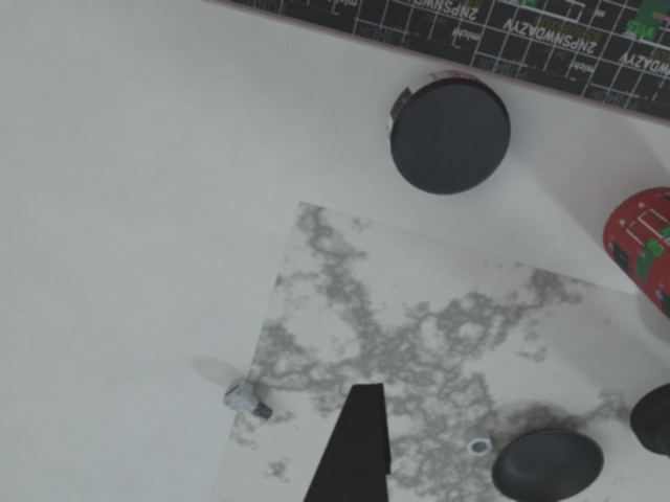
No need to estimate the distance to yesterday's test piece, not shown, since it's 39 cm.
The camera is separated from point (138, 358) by 50 cm.
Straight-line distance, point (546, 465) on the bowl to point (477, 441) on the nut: 10 cm.
